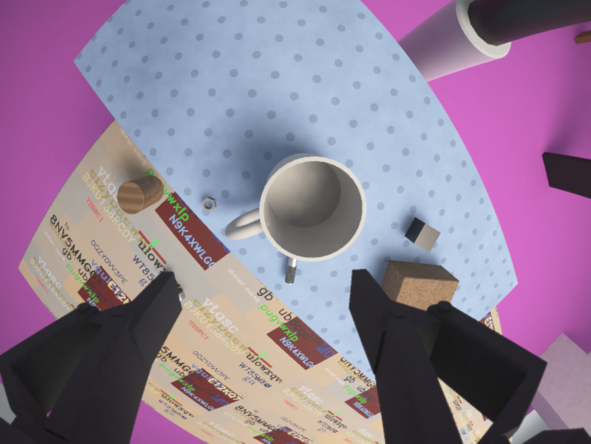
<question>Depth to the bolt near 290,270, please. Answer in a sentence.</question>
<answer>The camera is separated from the bolt near 290,270 by 0.272m.</answer>
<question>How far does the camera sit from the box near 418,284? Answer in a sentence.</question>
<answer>The distance from the camera to the box near 418,284 is 0.25m.</answer>
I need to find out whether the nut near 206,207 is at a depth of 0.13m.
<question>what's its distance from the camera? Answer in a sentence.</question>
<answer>The depth of the nut near 206,207 is 0.256m.</answer>
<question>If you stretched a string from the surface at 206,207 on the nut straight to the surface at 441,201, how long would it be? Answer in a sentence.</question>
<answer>The Euclidean distance from the surface at 206,207 on the nut to the surface at 441,201 measures 0.252m.</answer>
